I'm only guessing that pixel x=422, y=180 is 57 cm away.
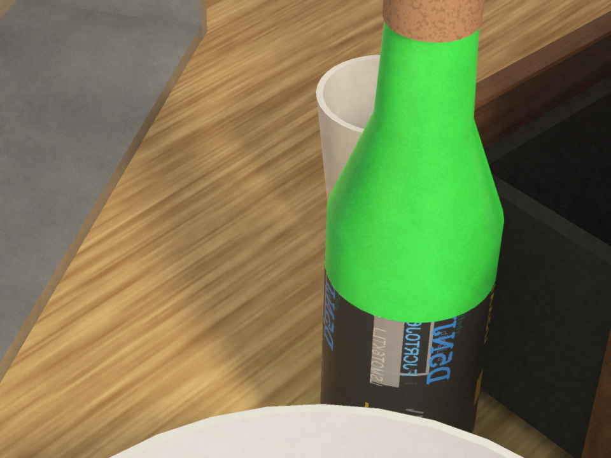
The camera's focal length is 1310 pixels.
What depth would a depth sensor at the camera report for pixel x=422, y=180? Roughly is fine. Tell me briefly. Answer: Somewhere near 41 cm.
